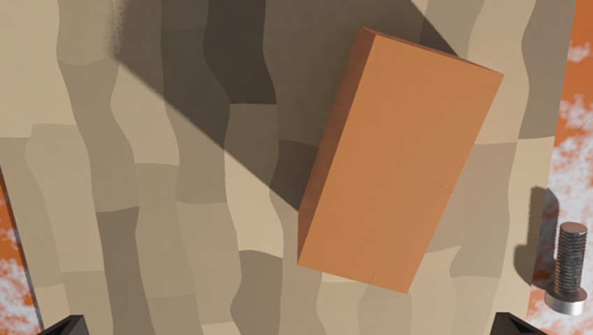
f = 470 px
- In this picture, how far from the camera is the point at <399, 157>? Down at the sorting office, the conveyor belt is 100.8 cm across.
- 14 cm.
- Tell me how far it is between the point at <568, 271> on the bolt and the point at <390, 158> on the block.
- 10.4 cm.
